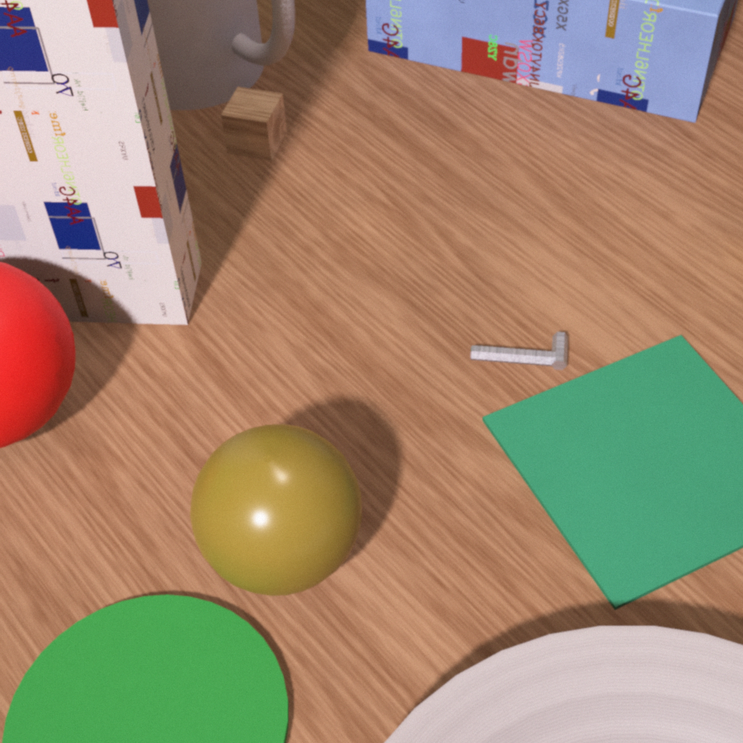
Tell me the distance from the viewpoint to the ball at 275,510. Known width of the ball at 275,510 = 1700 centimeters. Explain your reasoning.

1700 centimeters can't be right, so I'll go by the picture.
Real size ≈ 5.5 cm
Endpoints: (215, 570), (337, 448)
Apparent size = sqrt((337 - 215)^2 + (570 - 448)^2) = 173 px
Focal length ≈ 1170 px
Distance from the camera = focal length * real size / apparent size = 1170 * 5.5 / 173 = 37.2 cm
